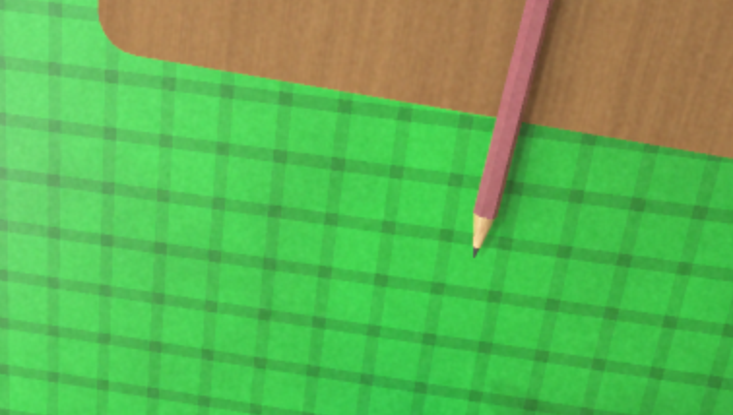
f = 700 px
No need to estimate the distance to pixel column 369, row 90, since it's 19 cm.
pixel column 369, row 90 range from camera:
19 cm.
